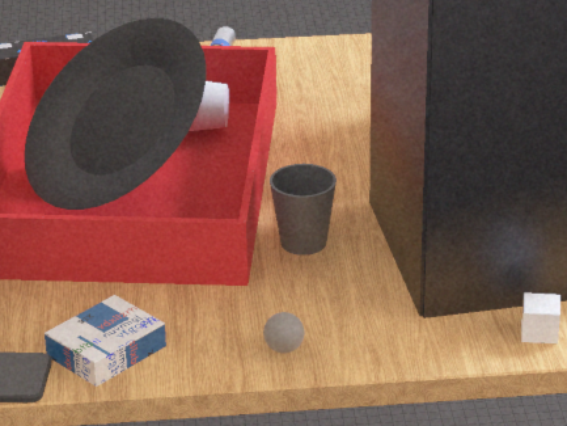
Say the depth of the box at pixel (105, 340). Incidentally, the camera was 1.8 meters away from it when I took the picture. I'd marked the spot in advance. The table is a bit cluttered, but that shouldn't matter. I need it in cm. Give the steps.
Depth = 180.0 cm (given)
So the depth is 180.0 cm.
